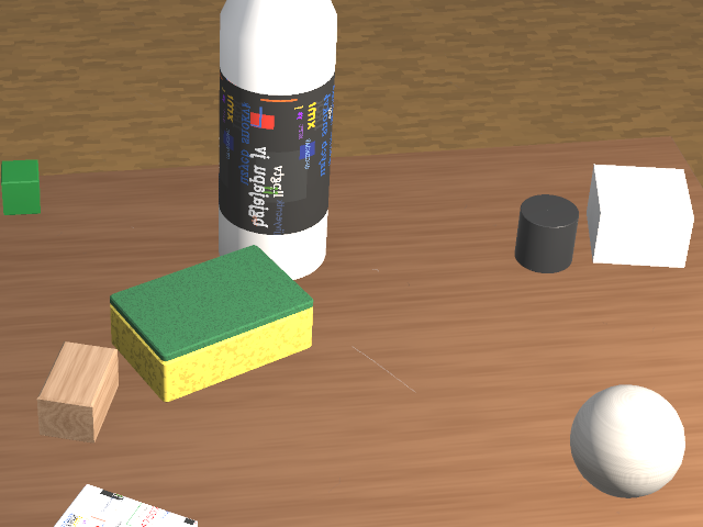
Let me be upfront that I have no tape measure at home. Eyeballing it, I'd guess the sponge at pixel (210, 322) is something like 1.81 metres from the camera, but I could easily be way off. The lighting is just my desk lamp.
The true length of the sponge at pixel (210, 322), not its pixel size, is 0.12 metres.
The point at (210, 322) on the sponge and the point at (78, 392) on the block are 0.1 metres apart.
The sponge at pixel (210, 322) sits 1.13 metres from the camera.
